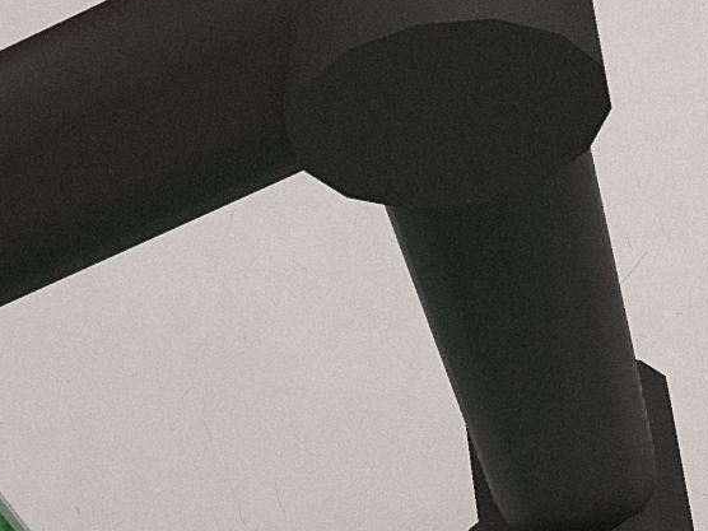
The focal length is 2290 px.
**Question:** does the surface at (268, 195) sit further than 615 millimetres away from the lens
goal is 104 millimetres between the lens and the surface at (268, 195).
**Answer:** Yes

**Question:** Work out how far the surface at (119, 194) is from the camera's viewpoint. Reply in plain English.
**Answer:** Close to 675 millimetres.

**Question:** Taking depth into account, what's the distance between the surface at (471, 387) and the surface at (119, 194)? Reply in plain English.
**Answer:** Somewhere around 224 millimetres.

